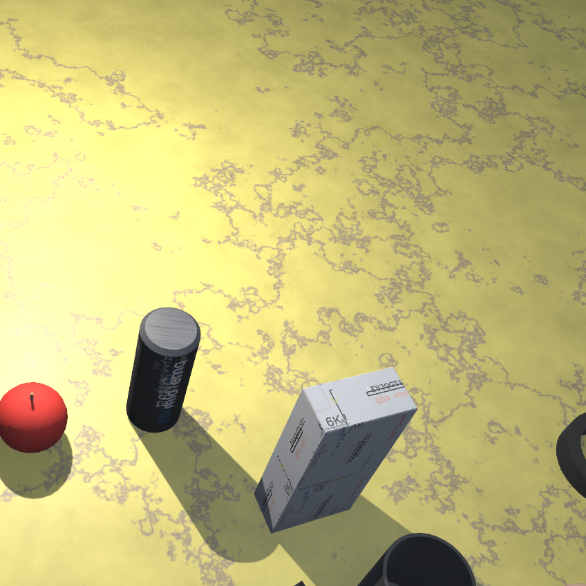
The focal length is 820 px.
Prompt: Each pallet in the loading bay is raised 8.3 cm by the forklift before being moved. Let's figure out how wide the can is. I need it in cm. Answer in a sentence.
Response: The true width of the can is 5.1 cm.

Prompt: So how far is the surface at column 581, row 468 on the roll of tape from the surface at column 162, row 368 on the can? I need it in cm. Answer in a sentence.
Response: From the surface at column 581, row 468 on the roll of tape to the surface at column 162, row 368 on the can it is 44.3 cm.

